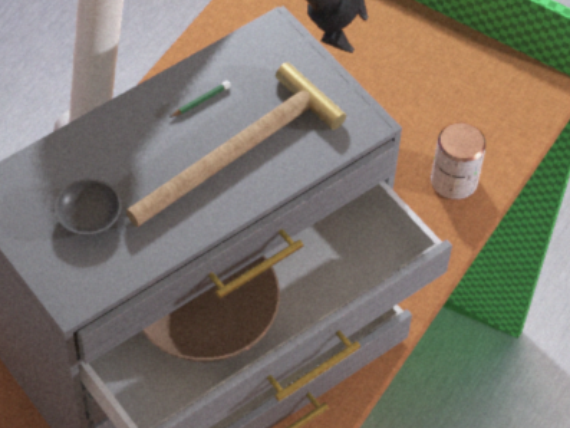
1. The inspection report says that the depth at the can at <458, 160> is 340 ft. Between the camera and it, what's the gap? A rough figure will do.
I think there's been a mix-up: it looks like 8 ft, not 340 ft.
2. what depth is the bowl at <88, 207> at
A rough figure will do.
Approximately 7 ft.
